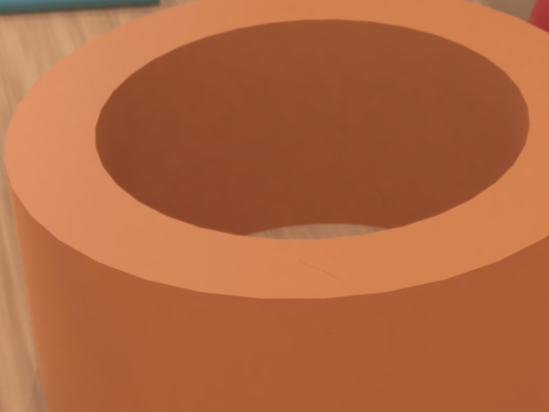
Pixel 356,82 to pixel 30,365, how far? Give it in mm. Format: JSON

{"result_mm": 84}

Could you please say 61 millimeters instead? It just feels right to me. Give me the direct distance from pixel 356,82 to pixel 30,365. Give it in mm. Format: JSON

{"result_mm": 84}

